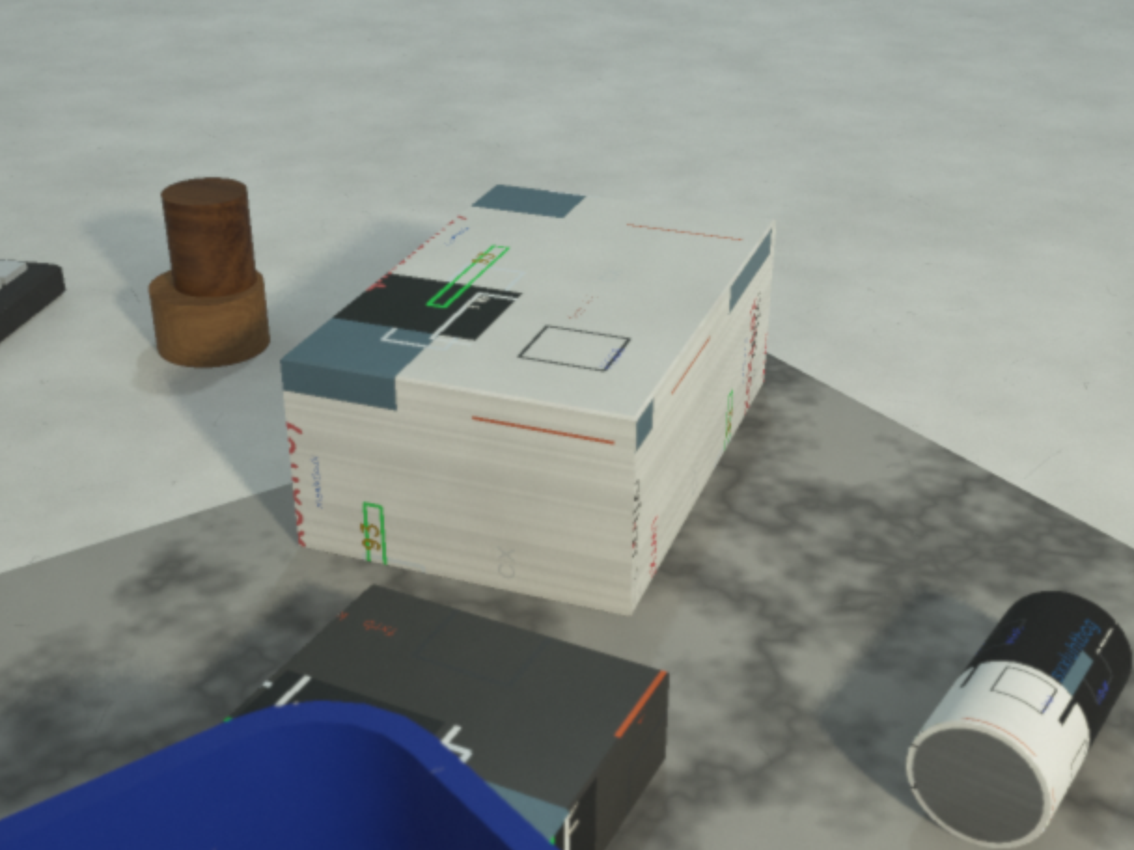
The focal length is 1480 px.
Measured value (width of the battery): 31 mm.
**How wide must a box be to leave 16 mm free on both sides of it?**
63 mm

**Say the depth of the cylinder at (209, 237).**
520 mm

